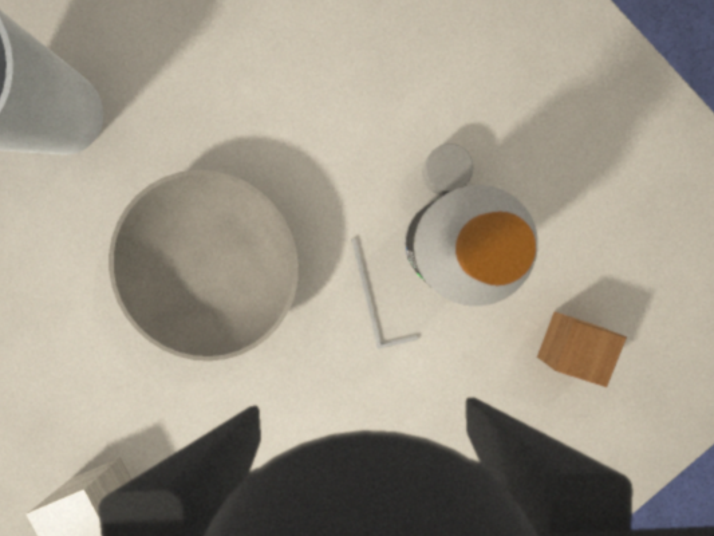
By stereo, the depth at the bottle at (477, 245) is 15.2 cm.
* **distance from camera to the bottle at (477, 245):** 15.2 cm
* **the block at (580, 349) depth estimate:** 22.8 cm
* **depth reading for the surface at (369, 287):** 25.8 cm
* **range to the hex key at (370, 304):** 25.6 cm
